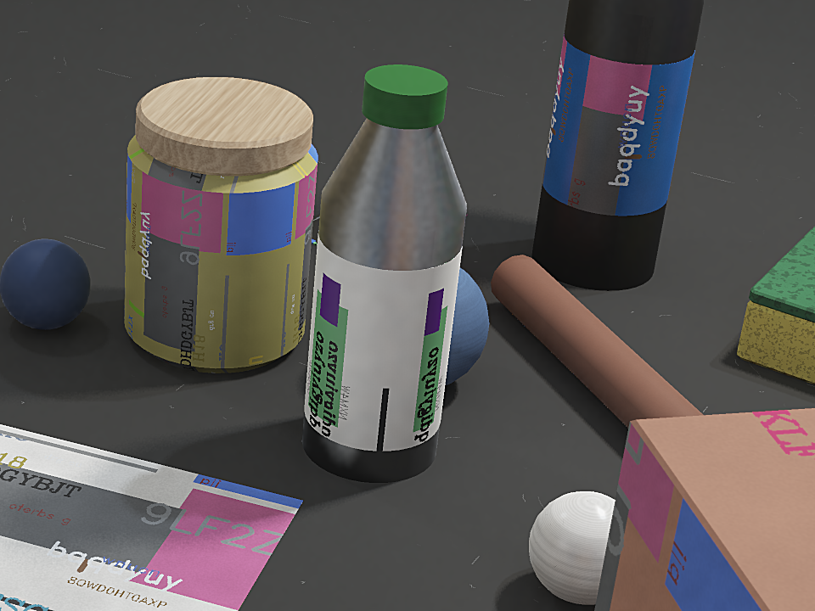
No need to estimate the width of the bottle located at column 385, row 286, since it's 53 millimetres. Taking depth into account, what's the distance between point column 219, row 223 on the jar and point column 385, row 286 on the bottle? Roughly 95 millimetres
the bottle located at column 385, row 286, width 53 millimetres
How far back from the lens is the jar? Roughly 701 millimetres
